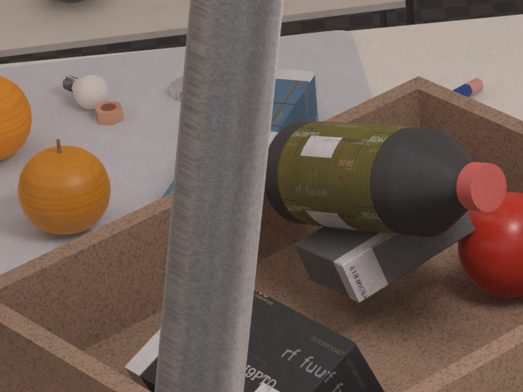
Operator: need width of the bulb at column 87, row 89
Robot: Approximately 0.03 m.
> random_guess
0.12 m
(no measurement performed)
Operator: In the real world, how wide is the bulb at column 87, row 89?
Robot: Approximately 0.03 m.
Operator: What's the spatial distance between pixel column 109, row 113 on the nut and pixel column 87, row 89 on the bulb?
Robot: They're about 0.03 m apart.
